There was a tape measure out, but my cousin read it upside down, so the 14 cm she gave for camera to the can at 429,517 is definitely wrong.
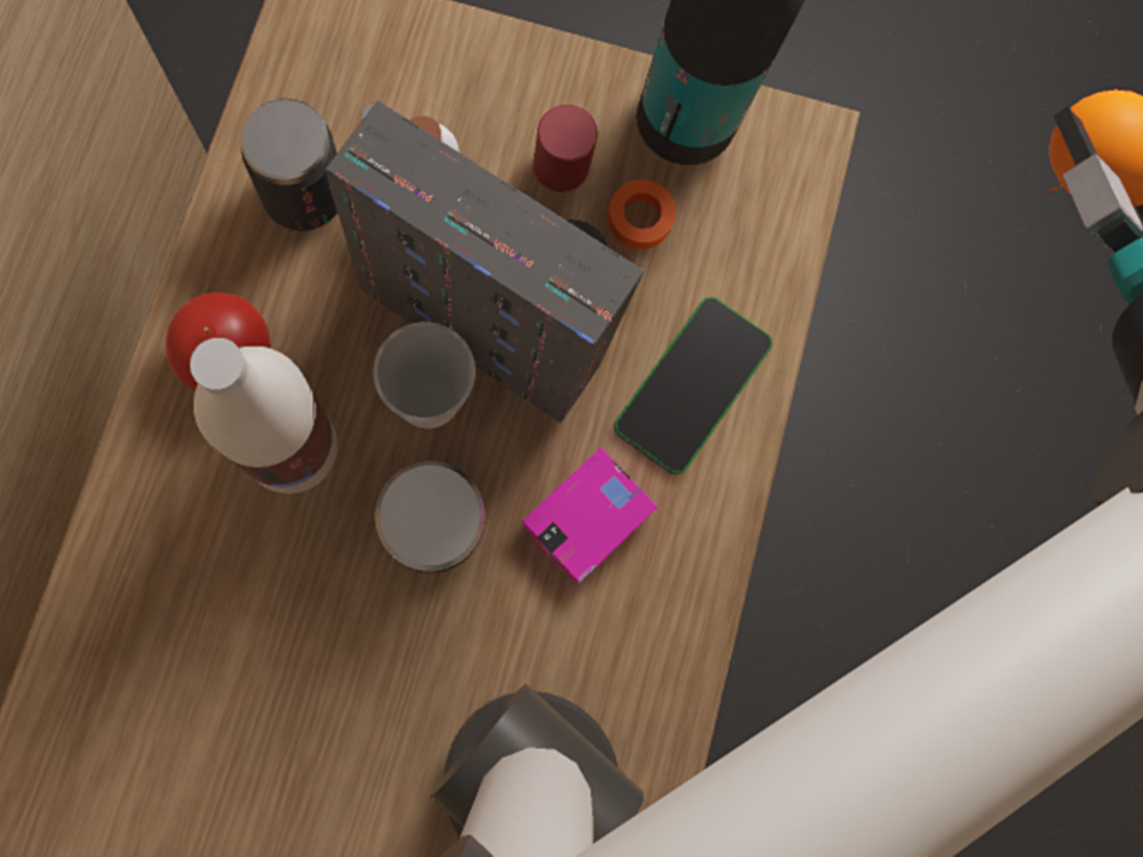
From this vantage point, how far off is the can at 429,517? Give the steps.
Physical span ~ 8.2 cm
Opposite edges: (376, 516), (483, 516)
Apparent span = 483 - 376 = 107 px
Focal length ~ 1230 px
Depth = focal length * physical span / apparent span = 1230 * 8.2 / 107 = 94.3 cm
